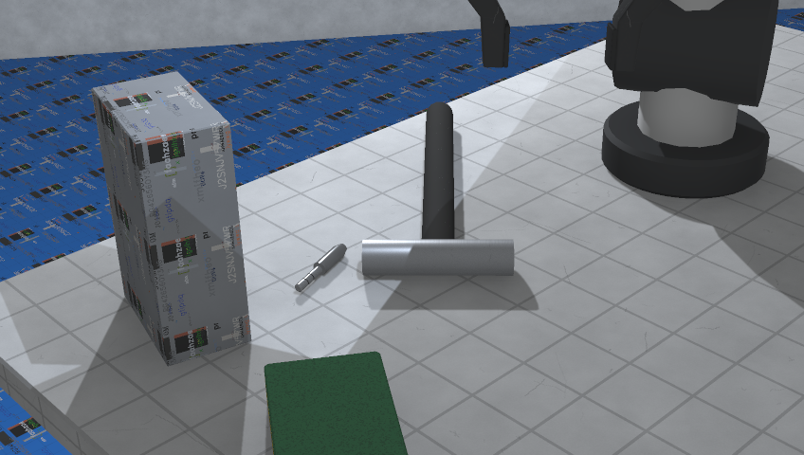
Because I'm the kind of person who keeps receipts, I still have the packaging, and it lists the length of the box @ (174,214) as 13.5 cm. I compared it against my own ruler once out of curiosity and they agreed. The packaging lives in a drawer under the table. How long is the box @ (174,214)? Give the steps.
Real size ≈ 13.5 cm (as stated)
No estimate is needed, so the answer is 13.5 cm.
